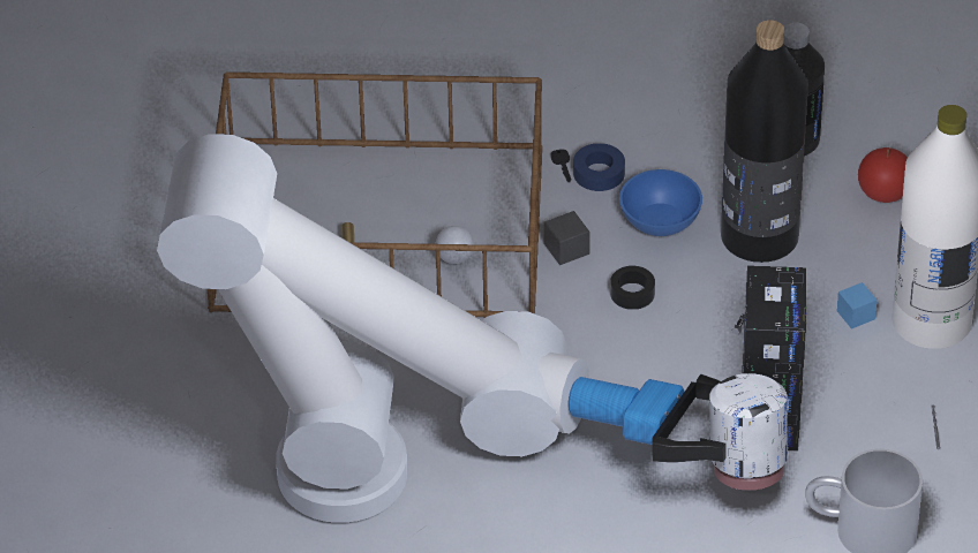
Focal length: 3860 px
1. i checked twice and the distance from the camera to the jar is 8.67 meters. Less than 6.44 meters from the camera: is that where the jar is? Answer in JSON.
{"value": false}
